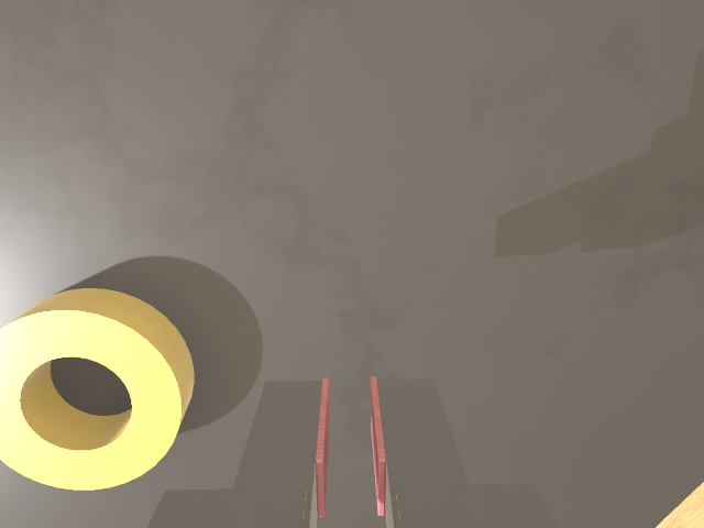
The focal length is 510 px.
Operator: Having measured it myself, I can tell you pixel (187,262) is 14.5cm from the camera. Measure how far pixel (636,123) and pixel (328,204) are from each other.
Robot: approx. 9cm
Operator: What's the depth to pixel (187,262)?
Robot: 14.5cm
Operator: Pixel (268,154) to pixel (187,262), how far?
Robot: approx. 3.8cm
